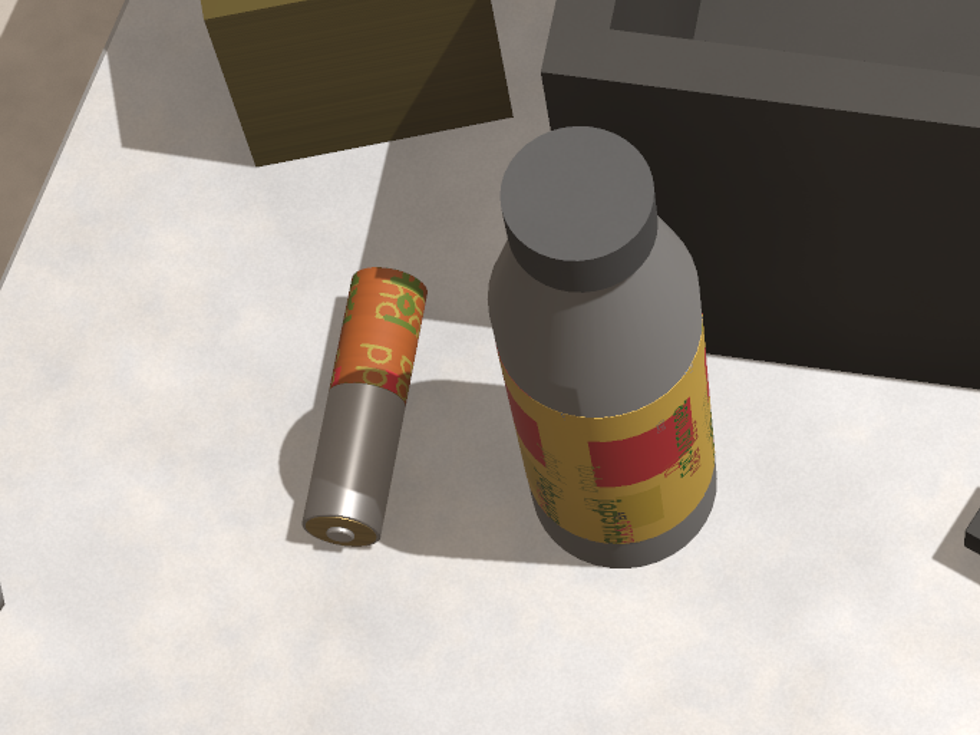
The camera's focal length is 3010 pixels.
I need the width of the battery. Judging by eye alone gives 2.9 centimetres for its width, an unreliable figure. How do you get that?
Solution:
Distance from the camera ≈ 70.2 cm
Edge pixels: (328, 399), (404, 414)
Span in the image = √((404 − 328)² + (414 − 399)²) = 77 px
True span = distance from the camera × span in the image ÷ focal length = 70.2 × 77 ÷ 3010 = 1.8 cm
